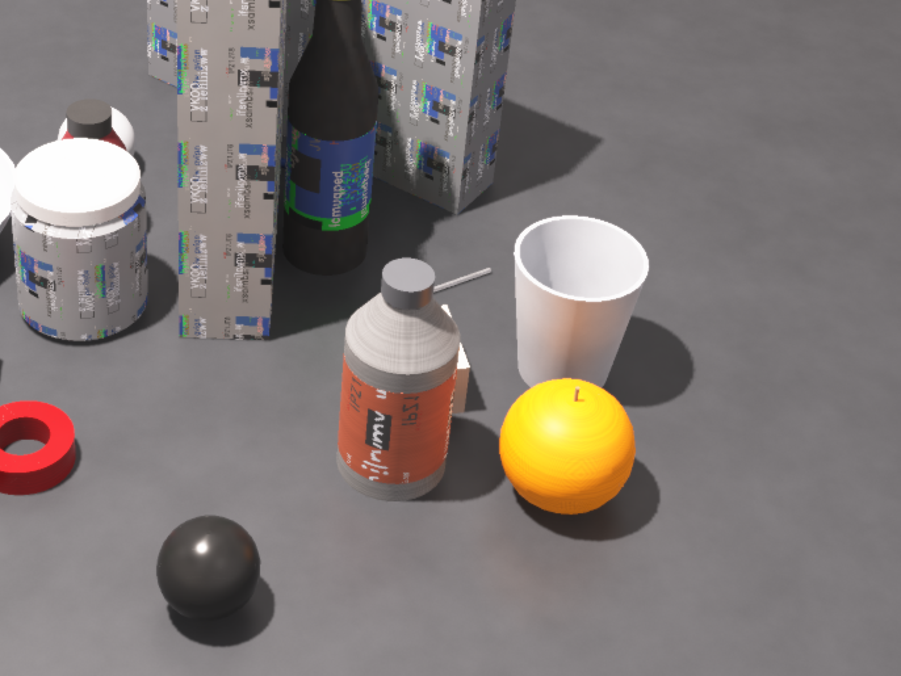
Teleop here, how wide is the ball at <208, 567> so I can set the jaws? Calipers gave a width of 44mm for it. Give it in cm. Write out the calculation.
Real span ≈ 4.4 cm (as stated)
There's nothing to calculate: the width is 4.4 cm.
